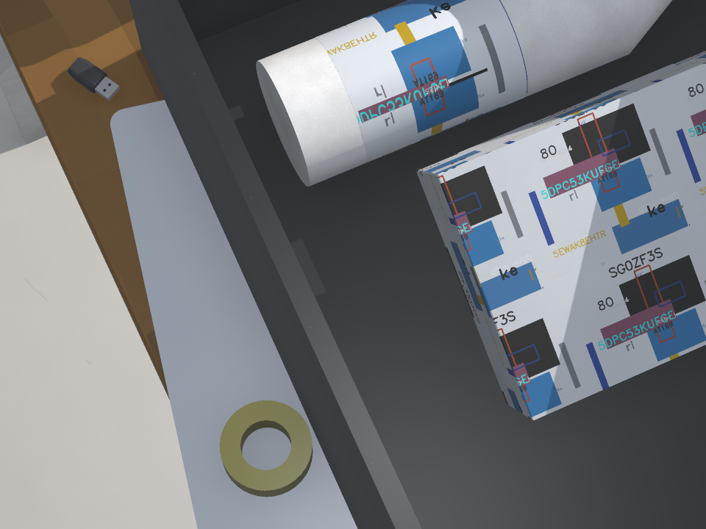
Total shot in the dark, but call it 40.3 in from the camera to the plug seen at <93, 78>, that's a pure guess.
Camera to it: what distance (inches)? 49.2 in
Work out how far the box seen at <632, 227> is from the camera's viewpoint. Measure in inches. 44.3 in
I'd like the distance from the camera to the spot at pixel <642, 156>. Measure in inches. 44.2 in
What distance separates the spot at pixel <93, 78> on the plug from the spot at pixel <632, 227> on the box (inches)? 15 in
